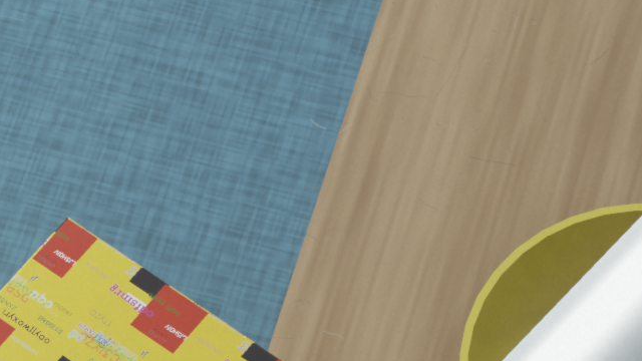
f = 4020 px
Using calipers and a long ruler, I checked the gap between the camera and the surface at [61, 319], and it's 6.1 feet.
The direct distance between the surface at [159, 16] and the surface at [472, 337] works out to 0.9 feet.
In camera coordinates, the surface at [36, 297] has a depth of 6.1 feet.
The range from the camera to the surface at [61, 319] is 6.1 feet.
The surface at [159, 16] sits 6.8 feet from the camera.
